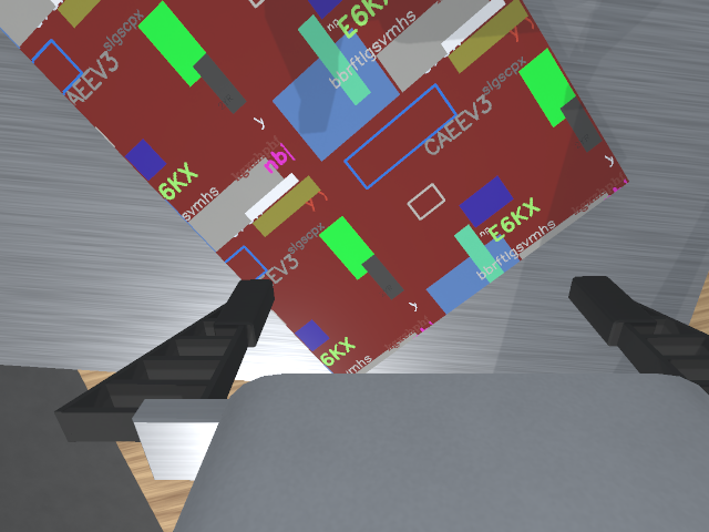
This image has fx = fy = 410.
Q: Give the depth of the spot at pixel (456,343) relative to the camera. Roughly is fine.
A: Around 23 centimetres.
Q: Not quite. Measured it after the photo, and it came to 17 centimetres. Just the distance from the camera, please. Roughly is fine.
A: 17 centimetres.
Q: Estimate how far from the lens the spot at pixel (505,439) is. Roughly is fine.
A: Around 4 centimetres.
